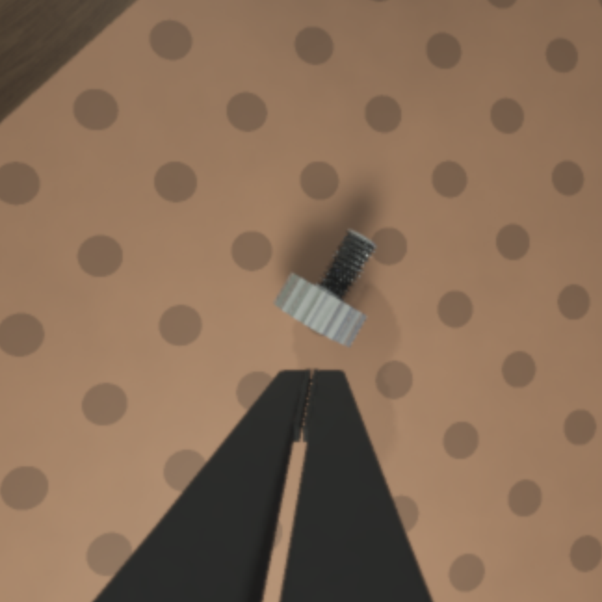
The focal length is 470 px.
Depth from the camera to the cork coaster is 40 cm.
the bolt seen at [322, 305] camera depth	24 cm
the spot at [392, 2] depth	27 cm
